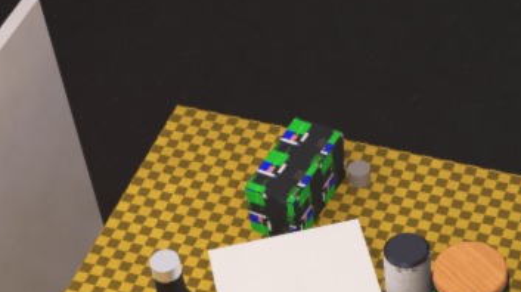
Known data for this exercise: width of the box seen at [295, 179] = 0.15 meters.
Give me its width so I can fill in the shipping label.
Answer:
0.15 meters
